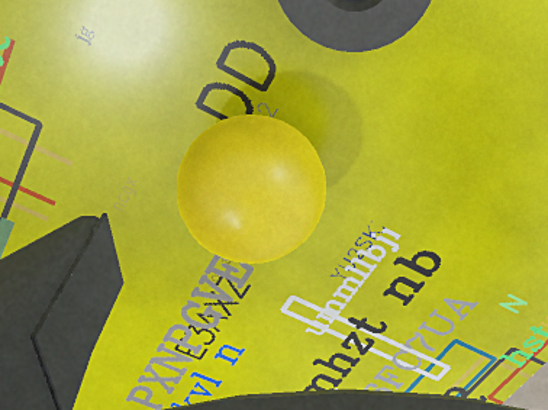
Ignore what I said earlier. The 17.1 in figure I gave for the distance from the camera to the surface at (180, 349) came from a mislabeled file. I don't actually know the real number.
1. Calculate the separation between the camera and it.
15.2 in.
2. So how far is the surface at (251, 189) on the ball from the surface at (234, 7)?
3.3 in.
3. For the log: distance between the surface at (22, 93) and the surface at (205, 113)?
3.4 in.
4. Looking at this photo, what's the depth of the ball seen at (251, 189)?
9.7 in.
